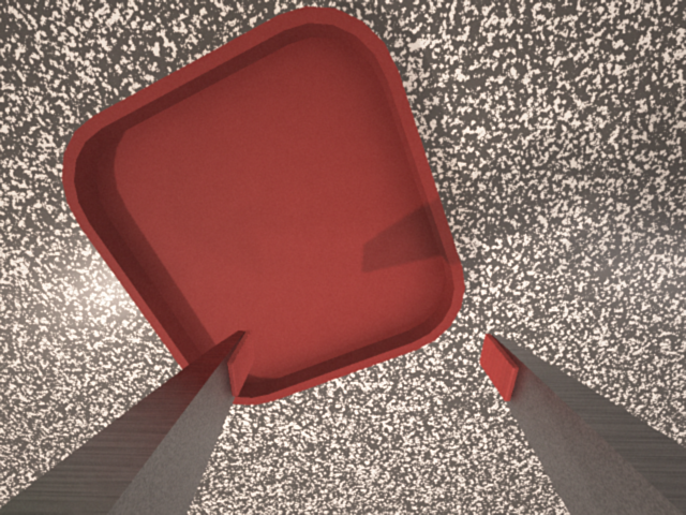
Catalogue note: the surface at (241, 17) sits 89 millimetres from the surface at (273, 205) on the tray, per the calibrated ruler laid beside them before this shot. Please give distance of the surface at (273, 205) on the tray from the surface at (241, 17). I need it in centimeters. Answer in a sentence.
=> Going straight from the surface at (273, 205) on the tray to the surface at (241, 17) covers 8.9 cm.
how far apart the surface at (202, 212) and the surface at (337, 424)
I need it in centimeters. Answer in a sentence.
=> A string stretched from the surface at (202, 212) to the surface at (337, 424) would measure 17.4 cm.
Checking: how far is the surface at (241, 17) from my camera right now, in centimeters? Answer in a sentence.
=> The distance between the lens and the surface at (241, 17) is 13.2 cm.
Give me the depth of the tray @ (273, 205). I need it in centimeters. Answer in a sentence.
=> The tray @ (273, 205) has a depth from the camera of 15.5 cm.
